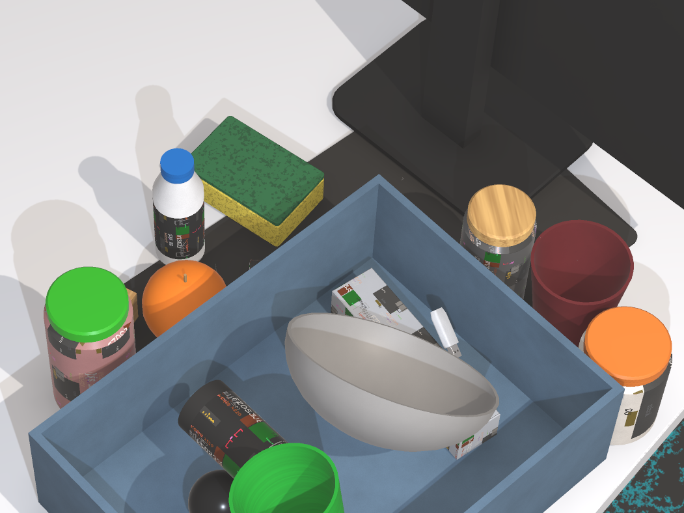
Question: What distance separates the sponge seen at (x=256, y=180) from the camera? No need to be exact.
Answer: 2.1 m.

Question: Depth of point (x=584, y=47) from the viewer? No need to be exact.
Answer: 2 m.

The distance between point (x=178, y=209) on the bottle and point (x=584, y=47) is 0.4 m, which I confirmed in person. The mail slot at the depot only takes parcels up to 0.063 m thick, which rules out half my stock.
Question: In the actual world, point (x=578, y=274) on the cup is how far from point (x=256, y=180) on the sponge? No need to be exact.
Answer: 0.3 m.

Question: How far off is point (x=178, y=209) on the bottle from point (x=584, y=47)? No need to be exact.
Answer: 0.4 m.

